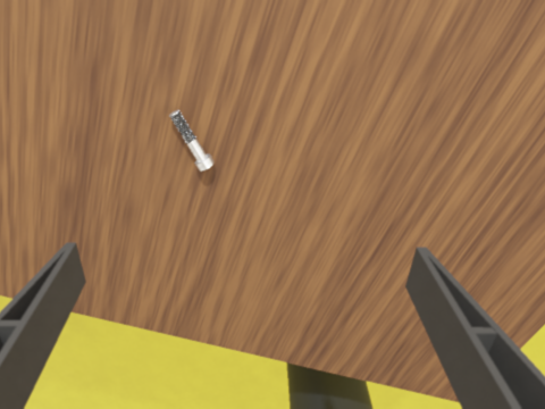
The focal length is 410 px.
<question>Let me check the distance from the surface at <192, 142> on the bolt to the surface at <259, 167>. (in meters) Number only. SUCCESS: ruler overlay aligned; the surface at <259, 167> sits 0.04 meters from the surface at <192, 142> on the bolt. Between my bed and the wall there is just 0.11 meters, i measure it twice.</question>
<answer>0.04</answer>
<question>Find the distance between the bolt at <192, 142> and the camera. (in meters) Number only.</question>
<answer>0.21</answer>
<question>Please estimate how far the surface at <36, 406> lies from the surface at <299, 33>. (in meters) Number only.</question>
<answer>1.8</answer>
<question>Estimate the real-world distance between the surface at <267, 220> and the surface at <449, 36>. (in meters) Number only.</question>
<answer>0.13</answer>
